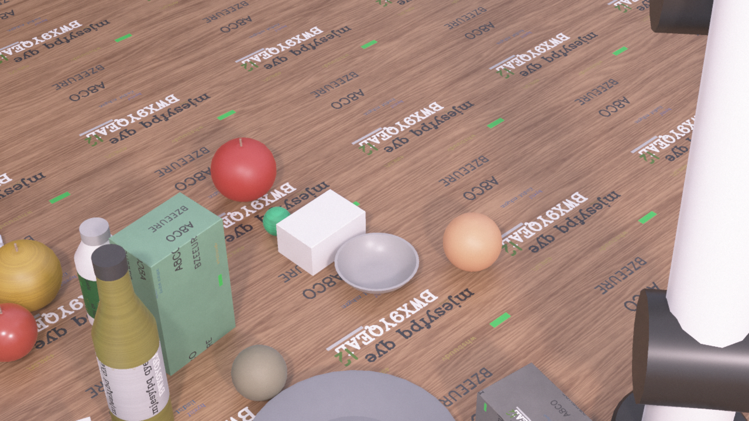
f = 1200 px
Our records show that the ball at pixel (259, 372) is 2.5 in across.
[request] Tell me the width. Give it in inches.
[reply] 2.5 in
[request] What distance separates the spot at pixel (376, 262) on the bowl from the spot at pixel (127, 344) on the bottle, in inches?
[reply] 16.6 in
